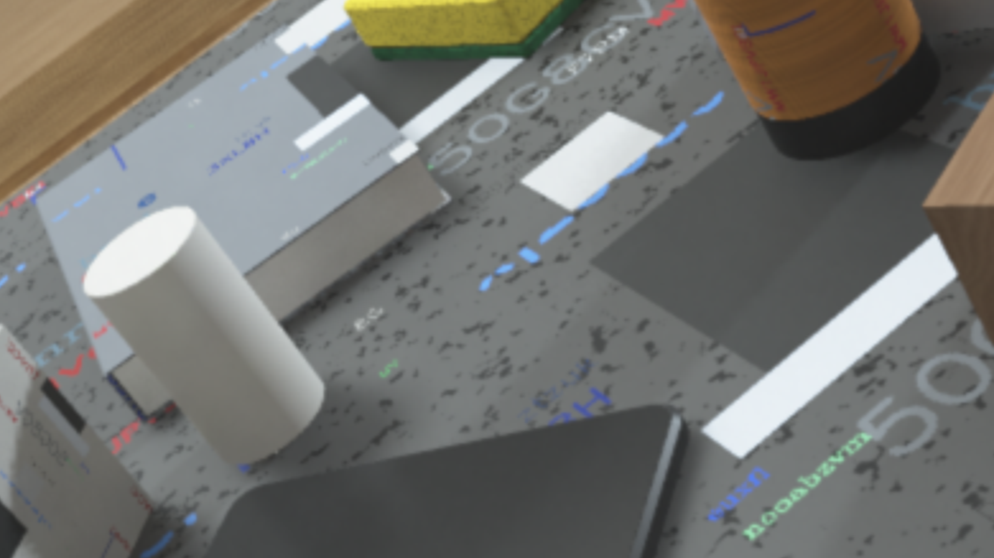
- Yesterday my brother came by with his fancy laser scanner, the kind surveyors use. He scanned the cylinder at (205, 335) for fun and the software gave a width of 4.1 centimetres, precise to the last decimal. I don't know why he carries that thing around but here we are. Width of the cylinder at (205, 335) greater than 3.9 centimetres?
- Yes.
